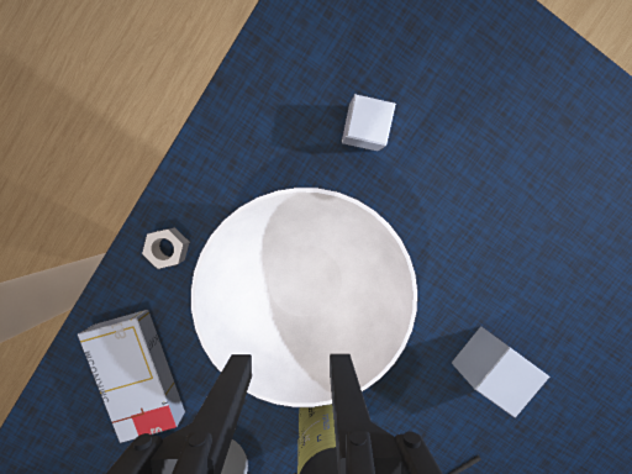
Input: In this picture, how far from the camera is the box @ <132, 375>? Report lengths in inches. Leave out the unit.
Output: 12
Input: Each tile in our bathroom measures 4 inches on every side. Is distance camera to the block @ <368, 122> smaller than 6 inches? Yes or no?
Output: no
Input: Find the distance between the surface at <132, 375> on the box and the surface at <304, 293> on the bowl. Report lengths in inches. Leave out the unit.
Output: 7
